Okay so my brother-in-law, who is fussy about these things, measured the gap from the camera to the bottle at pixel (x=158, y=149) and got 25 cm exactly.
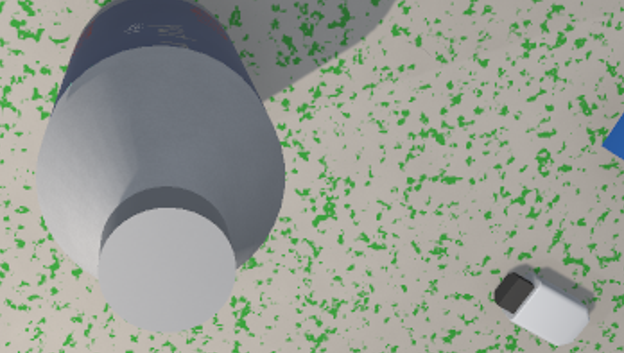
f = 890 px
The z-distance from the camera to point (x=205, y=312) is 23.1 cm.
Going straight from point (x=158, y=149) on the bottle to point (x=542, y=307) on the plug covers 30.4 cm.
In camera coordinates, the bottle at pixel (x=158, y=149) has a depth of 25 cm.
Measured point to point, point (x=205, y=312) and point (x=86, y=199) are 5.2 cm apart.
